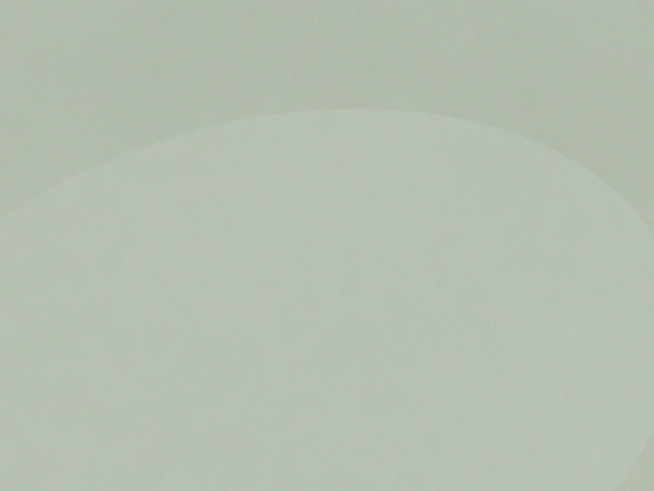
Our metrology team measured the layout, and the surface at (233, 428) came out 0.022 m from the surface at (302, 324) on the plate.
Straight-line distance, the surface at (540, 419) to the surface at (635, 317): 0.023 m.
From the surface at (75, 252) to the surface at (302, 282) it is 0.037 m.
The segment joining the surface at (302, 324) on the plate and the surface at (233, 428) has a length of 0.022 m.
